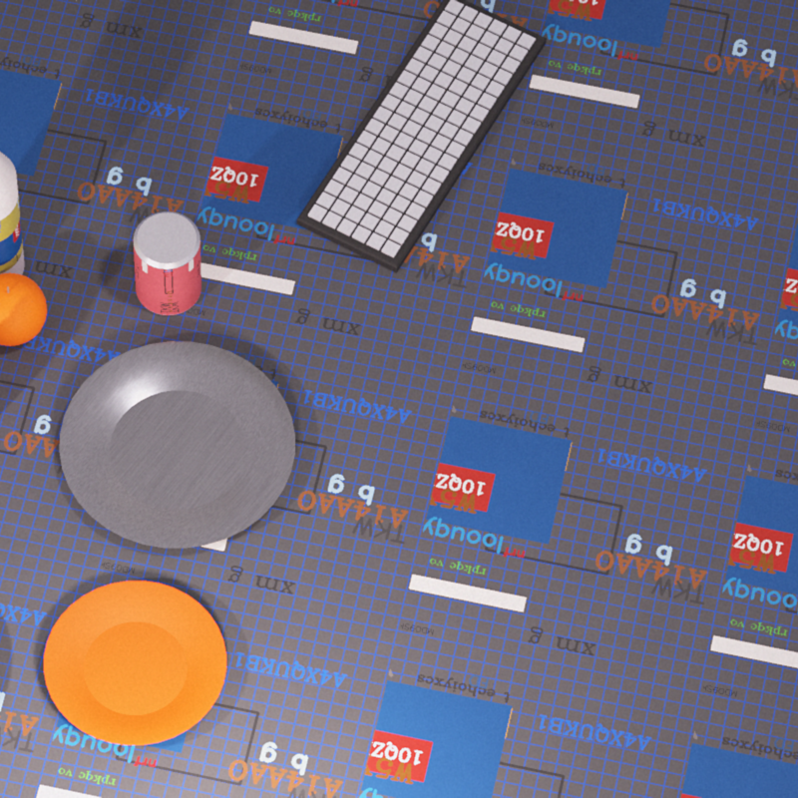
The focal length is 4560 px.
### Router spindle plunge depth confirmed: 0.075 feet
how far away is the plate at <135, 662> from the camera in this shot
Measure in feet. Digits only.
16.1

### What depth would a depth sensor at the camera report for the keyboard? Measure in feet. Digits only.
17.1

